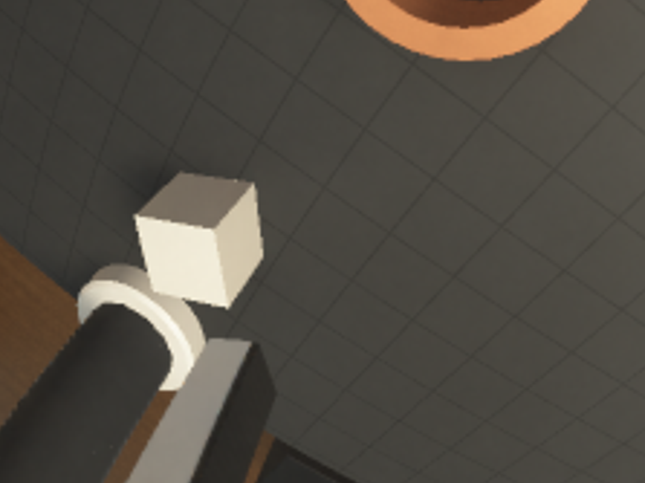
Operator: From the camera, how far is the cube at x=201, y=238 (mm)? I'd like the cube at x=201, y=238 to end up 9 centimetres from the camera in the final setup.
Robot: 289 mm
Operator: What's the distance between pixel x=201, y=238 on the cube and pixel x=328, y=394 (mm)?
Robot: 151 mm
